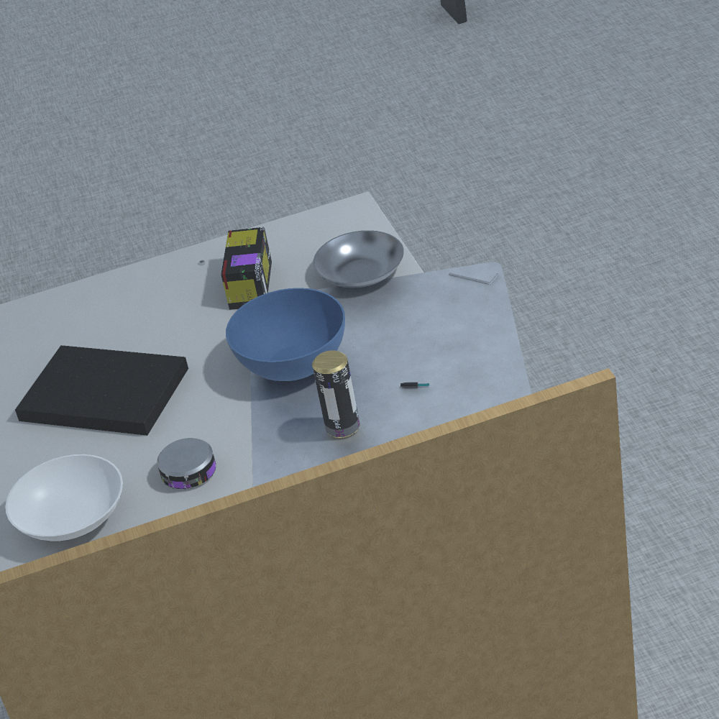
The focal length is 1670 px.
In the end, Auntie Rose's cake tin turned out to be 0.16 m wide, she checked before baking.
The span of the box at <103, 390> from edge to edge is 0.24 m.
